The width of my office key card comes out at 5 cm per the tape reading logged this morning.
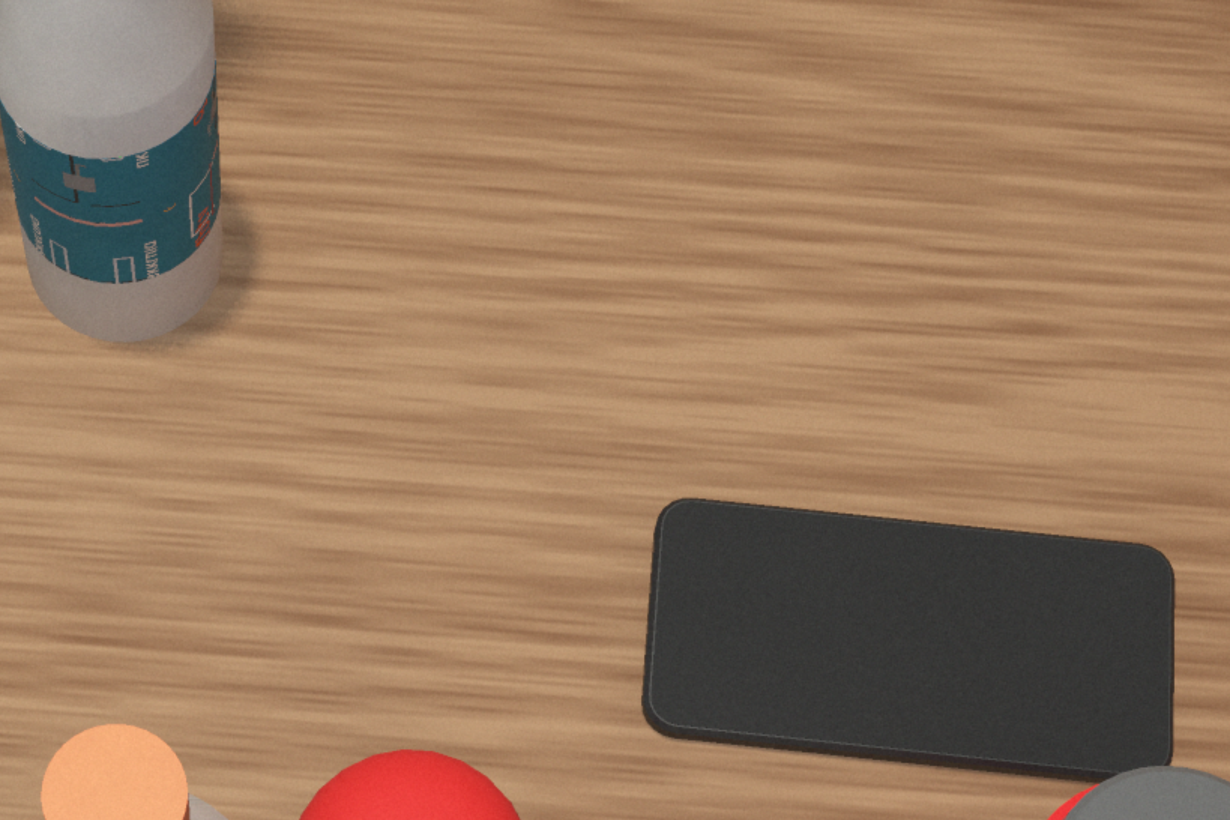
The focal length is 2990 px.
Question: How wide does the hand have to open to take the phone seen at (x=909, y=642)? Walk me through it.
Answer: Depth ≈ 85.9 cm
Opposite edges: (901, 761), (925, 521)
Size in pixels = √((925 - 901)² + (761 - 521)²) = 241 px
Physical size = depth · size in pixels / focal length = 85.9 · 241 / 2990 = 6.9 cm
